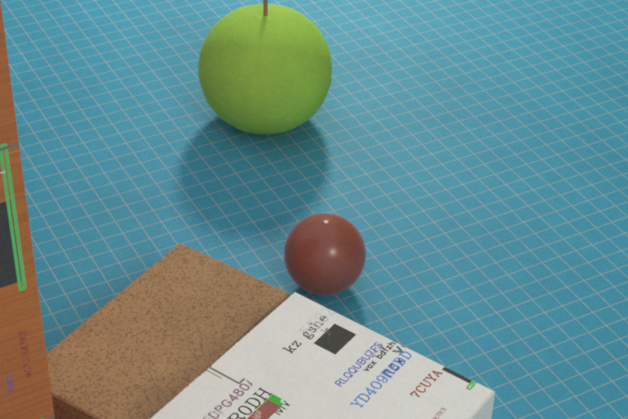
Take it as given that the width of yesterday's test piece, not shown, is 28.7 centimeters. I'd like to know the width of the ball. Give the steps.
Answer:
Depth ≈ 65.9 cm
Endpoints: (284, 254), (365, 254)
Size in the image = 365 − 284 = 81 px
Focal length ≈ 1380 px
Real size = depth × size in the image / focal length = 65.9 × 81 / 1380 = 3.9 cm
